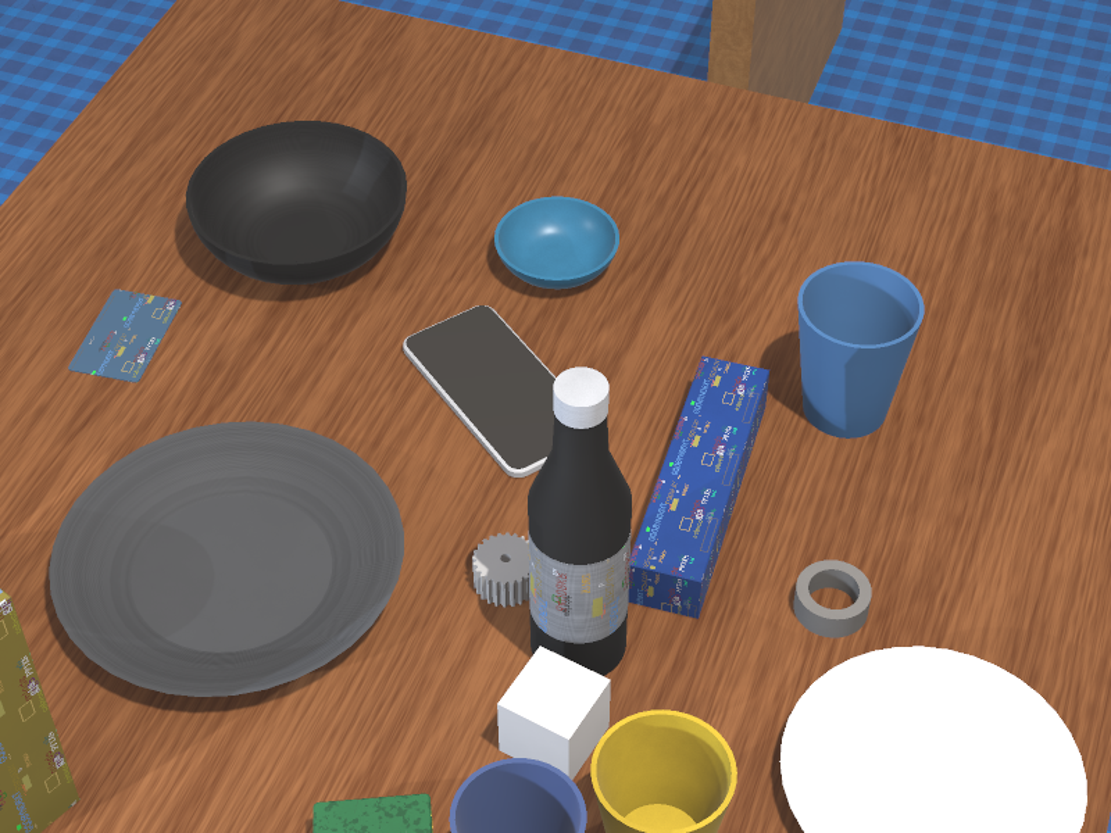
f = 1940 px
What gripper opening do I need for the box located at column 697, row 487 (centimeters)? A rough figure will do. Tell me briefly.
I'd put it at 5 cm.
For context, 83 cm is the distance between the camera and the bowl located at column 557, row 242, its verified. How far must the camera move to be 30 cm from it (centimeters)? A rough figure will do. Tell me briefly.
It works out to 53 cm.
